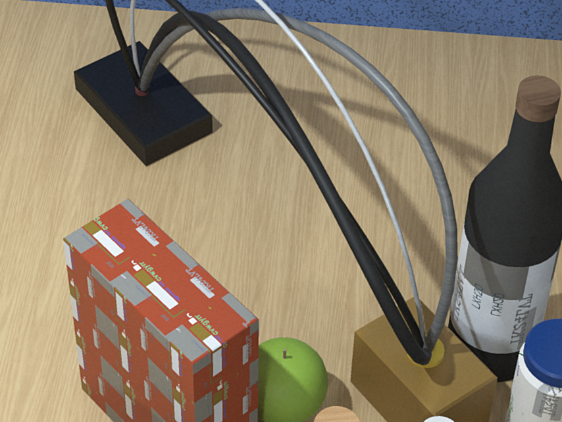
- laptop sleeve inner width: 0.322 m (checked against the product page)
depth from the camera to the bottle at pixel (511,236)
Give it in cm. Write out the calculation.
Actual span ≈ 7.4 cm
Opposite edges: (465, 216), (561, 238)
Span in pixels = √((561 − 465)² + (238 − 216)²) = 98 px
Focal length ≈ 1610 px
Distance = focal length × actual span / span in pixels = 1610 × 7.4 / 98 = 121.6 cm
